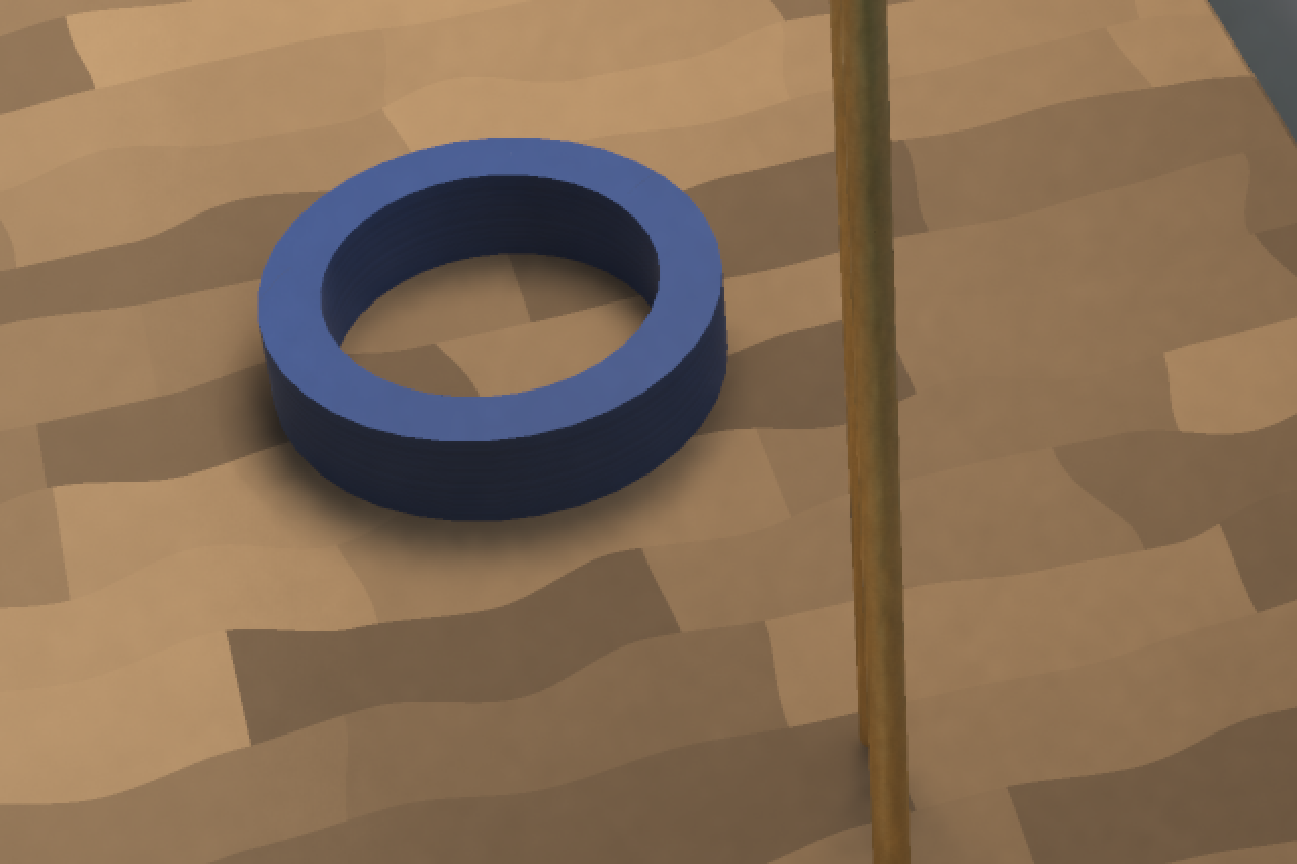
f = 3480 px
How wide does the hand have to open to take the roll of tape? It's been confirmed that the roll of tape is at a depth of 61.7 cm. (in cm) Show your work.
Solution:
Distance = 61.7 cm (your figure)
Endpoints: (265, 357), (723, 300)
Apparent size = √((723 − 265)² + (357 − 300)²) = 462 px
Actual size = distance × apparent size / focal length = 61.7 × 462 / 3480 = 8.2 cm
